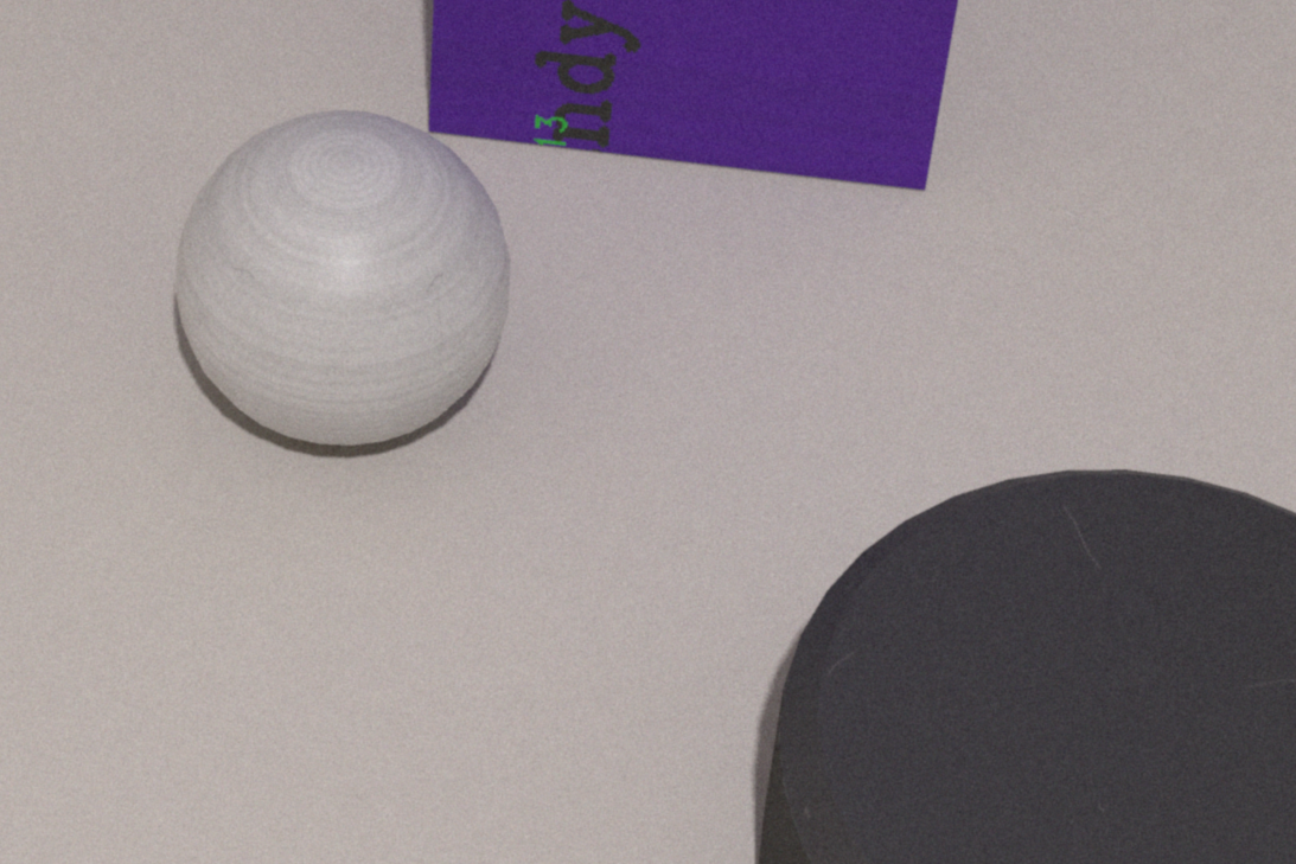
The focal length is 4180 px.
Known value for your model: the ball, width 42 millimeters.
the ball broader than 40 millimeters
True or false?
True

